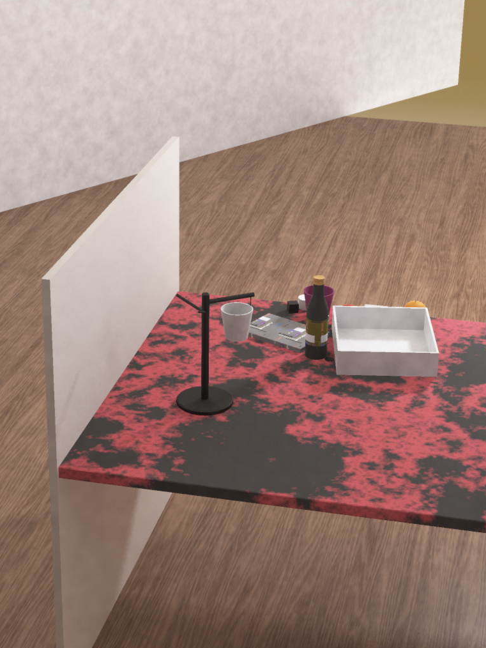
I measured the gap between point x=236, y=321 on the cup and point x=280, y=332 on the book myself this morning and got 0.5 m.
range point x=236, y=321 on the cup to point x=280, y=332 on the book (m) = 0.5
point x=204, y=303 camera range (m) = 3.66
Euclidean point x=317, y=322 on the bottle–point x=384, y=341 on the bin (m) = 0.26
